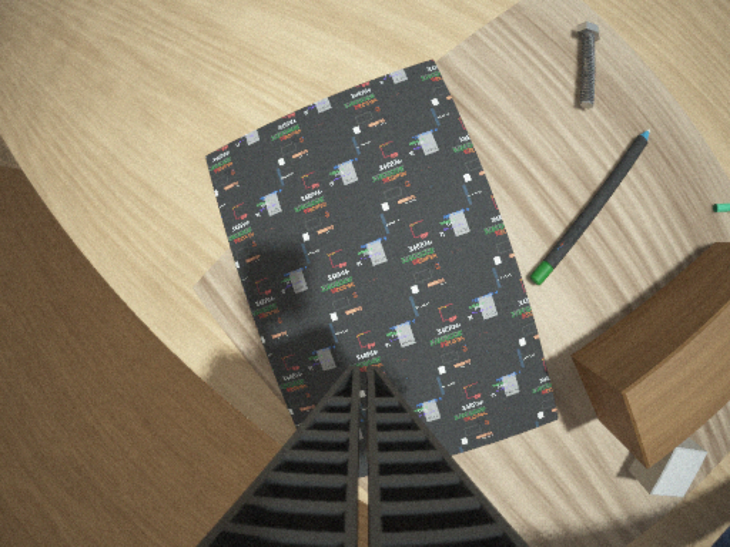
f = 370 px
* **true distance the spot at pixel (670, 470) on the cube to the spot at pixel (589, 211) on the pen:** 0.185 m
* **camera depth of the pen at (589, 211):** 0.197 m
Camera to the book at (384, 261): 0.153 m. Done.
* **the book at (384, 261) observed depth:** 0.153 m
